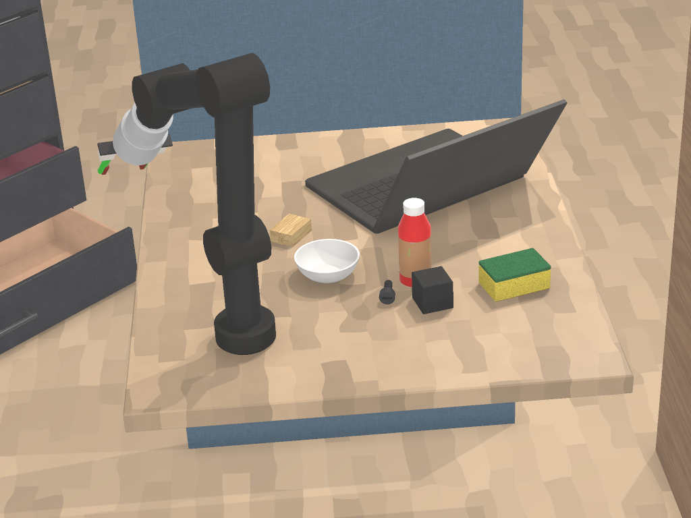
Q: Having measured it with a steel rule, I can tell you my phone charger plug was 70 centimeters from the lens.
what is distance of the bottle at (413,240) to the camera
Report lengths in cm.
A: about 211 centimeters
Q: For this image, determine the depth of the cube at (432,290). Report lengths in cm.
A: about 208 centimeters
